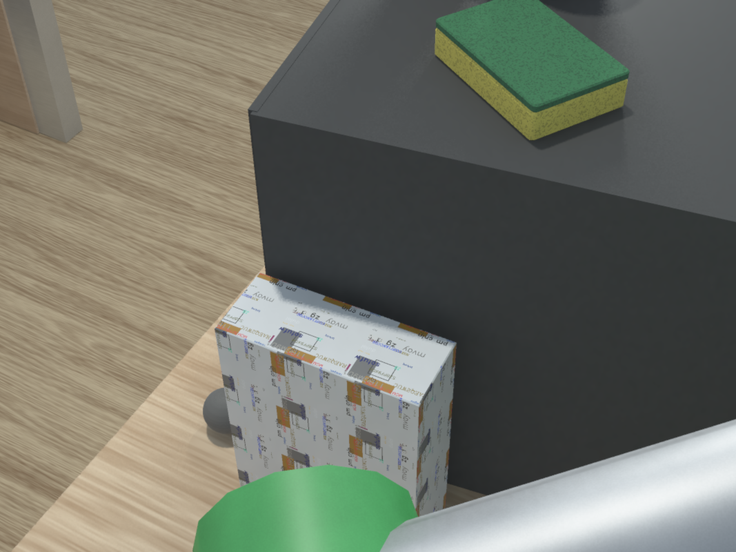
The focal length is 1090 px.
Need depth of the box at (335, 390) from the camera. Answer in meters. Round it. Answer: 0.74 meters
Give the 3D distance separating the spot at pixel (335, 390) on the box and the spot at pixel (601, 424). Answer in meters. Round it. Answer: 0.2 meters
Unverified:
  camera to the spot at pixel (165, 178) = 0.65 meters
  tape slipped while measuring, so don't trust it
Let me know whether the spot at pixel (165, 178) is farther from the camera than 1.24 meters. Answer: yes
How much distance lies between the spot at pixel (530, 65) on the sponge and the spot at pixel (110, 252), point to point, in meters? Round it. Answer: 1.76 meters
